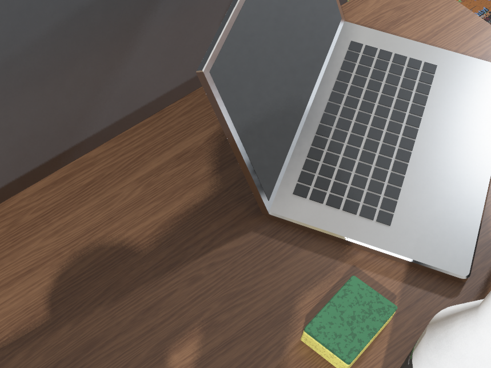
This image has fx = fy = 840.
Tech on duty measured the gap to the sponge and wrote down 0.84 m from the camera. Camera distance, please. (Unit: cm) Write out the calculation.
Distance from the camera ≈ 84.0 cm (given)
So the depth is 84.0 cm.
